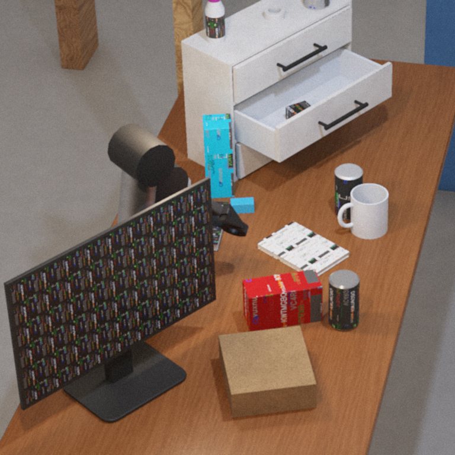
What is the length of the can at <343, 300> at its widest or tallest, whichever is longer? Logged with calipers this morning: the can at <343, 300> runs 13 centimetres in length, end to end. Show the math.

True span = 13.0 cm (given)
So the length is 13.0 cm.
